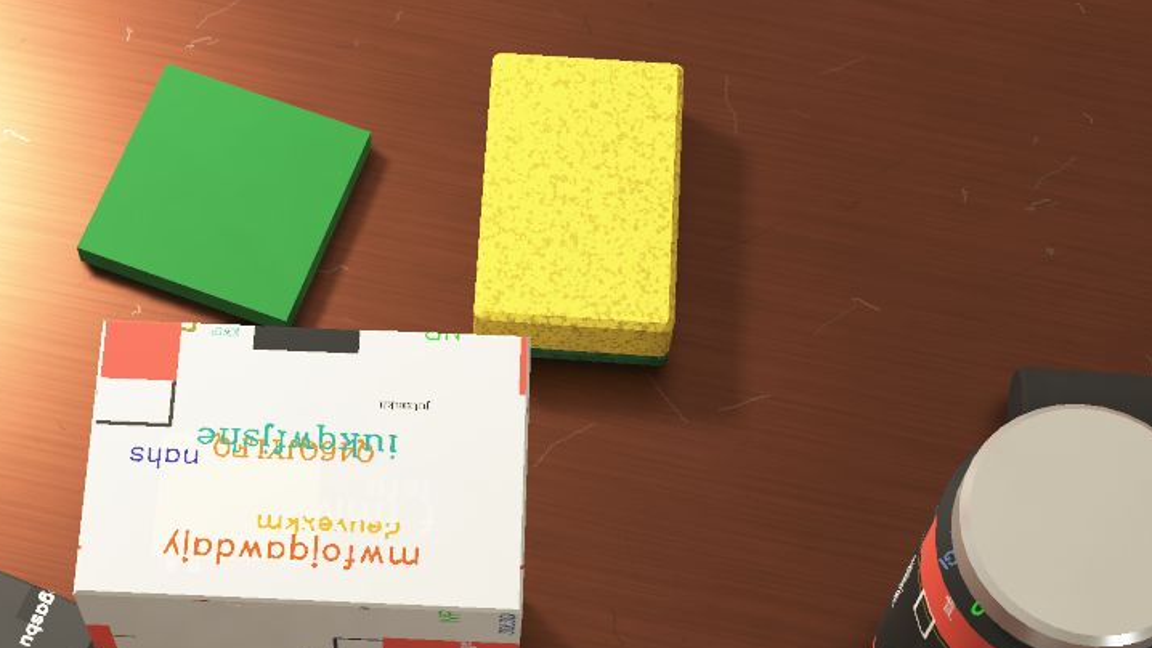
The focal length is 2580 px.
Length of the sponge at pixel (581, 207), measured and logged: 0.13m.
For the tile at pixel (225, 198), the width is 0.098m.
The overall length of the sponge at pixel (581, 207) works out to 0.13m.
